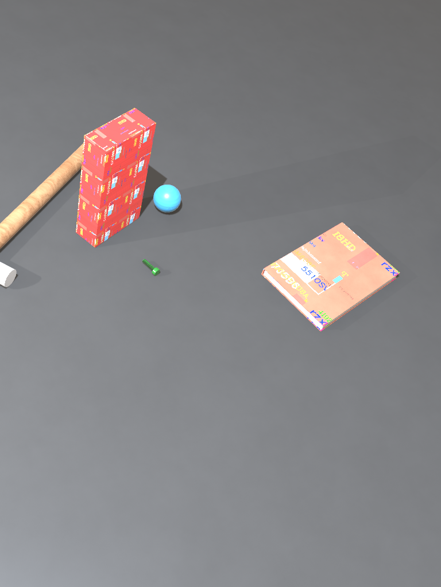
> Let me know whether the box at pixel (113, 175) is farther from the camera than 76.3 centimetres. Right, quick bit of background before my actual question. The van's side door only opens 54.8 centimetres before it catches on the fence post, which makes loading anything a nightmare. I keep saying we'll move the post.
Yes
